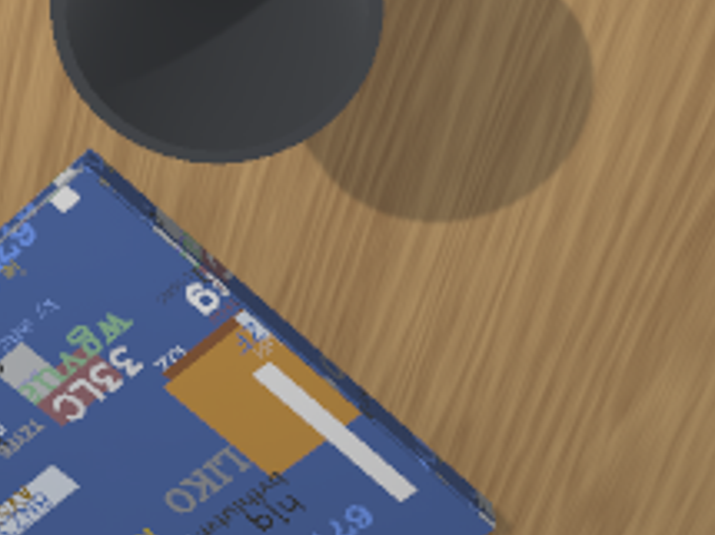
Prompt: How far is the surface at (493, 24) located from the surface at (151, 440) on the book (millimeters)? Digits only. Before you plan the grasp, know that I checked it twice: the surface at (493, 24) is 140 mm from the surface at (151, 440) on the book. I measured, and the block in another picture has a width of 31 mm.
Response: 140

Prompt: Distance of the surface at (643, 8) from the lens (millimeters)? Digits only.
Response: 366

